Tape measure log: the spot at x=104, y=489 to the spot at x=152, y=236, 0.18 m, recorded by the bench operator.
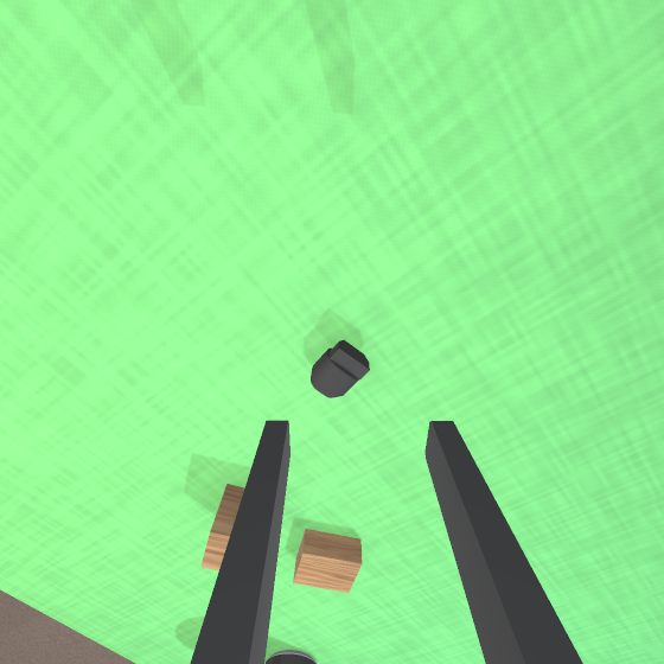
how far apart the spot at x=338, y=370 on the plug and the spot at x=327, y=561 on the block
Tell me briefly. I get 0.15 m.
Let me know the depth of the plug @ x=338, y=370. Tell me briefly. 0.18 m.
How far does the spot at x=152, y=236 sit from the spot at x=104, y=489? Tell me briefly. I get 0.18 m.
